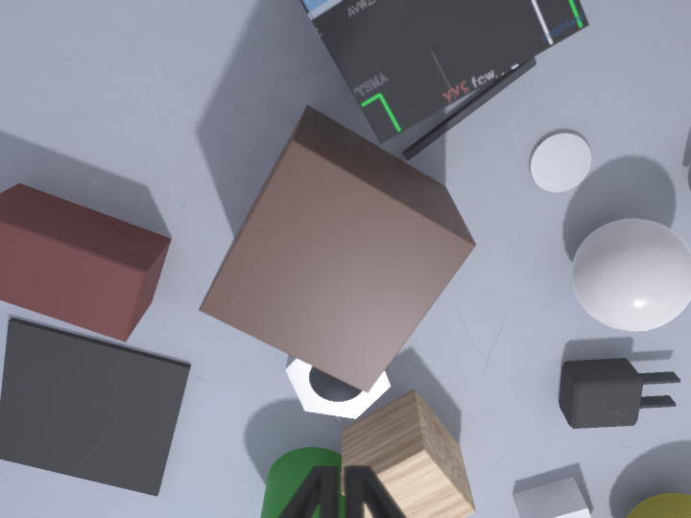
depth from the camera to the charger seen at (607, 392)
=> Around 0.249 metres
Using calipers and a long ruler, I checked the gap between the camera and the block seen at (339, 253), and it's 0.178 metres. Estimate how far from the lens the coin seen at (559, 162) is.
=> Around 0.228 metres
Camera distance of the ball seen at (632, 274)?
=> Around 0.206 metres
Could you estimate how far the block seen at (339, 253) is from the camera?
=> 0.178 metres
